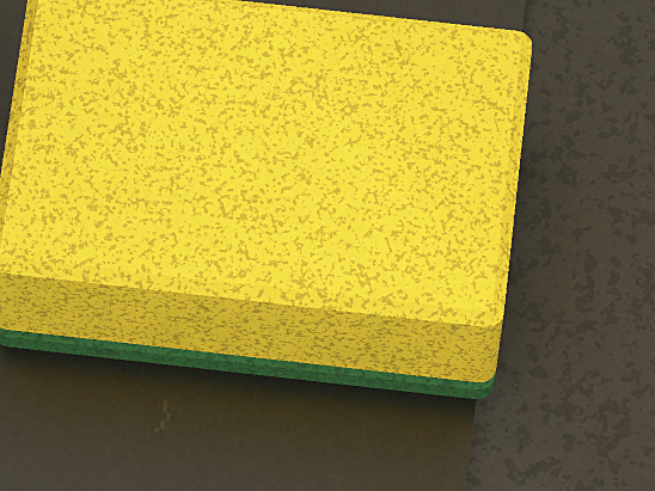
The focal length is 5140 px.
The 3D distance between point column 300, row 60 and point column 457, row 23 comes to 50 mm.
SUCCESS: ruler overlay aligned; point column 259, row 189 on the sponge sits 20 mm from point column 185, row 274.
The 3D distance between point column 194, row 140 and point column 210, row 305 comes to 29 mm.
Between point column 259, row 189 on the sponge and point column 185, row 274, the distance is 20 mm.
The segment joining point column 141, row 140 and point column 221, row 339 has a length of 36 mm.
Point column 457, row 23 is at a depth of 909 mm.
